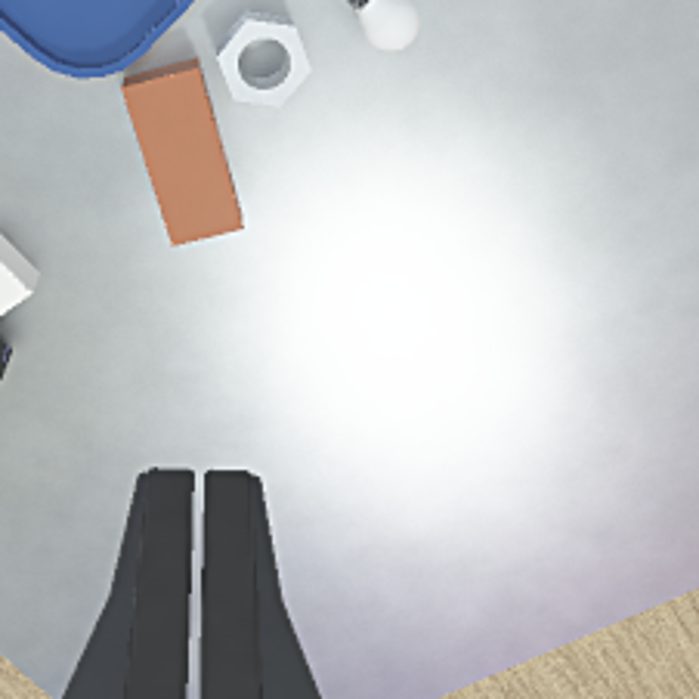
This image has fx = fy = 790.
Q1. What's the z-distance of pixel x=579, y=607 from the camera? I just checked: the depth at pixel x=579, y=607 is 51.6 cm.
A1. 51.6 cm.

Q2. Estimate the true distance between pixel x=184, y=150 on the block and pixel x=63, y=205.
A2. About 6.4 cm.

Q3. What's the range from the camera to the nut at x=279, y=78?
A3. About 29.4 cm.

